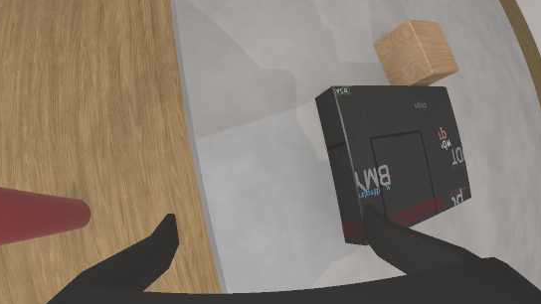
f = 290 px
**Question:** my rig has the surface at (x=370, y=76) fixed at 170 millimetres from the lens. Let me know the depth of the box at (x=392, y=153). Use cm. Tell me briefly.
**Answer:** 14 centimetres from the camera.

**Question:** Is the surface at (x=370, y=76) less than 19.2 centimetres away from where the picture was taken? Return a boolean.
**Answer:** true

